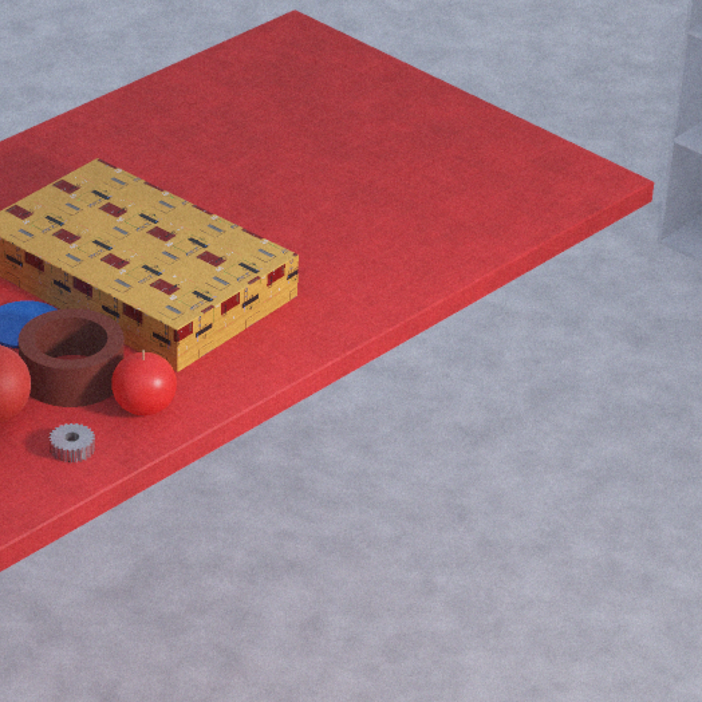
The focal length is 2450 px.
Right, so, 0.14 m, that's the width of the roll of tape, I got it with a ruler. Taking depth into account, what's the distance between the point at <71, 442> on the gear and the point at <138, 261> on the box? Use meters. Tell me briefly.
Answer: 0.37 m
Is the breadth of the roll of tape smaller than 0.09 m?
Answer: No.
